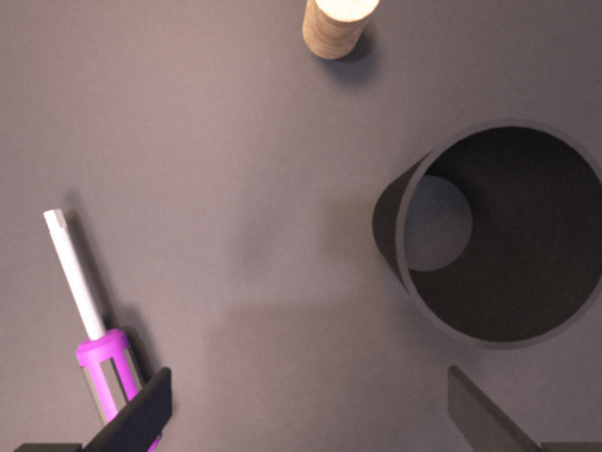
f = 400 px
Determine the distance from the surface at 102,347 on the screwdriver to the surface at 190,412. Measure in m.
0.066 m

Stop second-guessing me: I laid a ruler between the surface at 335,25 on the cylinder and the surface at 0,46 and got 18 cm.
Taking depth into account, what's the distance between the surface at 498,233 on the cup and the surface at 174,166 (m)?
0.182 m

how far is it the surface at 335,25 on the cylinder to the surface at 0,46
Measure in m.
0.18 m

